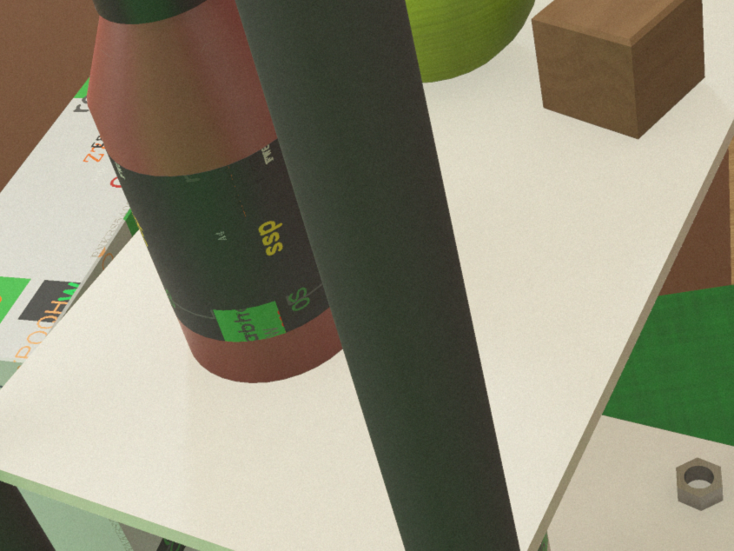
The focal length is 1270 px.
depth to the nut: 22.3 inches
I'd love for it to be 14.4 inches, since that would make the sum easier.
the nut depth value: 22.3 inches
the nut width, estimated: 0.8 inches
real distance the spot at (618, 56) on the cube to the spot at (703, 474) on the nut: 11.3 inches
